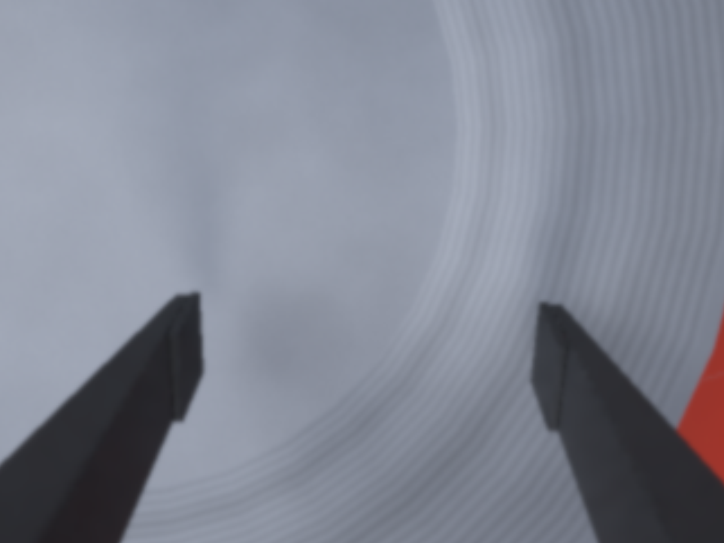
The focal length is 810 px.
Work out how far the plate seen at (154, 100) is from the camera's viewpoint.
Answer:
16.5 cm
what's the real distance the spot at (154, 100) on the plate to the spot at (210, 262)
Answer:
3.5 cm
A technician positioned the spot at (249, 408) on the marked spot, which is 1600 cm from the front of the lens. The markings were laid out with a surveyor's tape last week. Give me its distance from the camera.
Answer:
About 16.9 cm, going by the photo. Is 1600 cm a typo?
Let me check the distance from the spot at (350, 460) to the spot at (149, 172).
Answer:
7.2 cm
